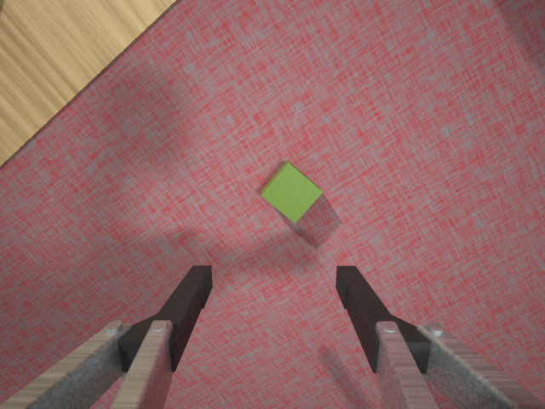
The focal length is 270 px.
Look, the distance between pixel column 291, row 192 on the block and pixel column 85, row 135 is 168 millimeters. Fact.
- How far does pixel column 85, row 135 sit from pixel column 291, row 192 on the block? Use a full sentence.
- The segment joining pixel column 291, row 192 on the block and pixel column 85, row 135 has a length of 168 millimeters.
